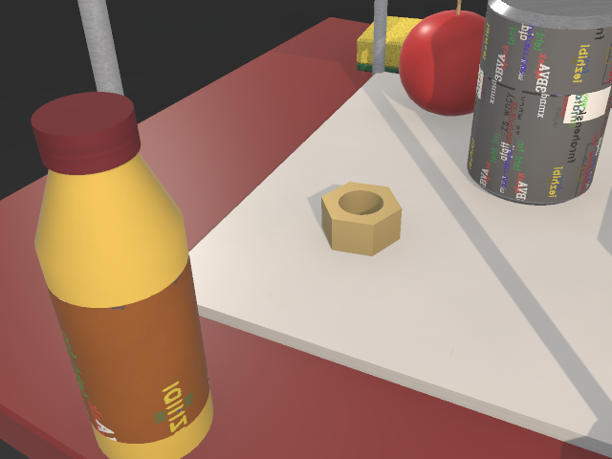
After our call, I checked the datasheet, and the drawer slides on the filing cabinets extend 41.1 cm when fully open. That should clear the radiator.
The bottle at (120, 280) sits 21.2 cm from the camera.
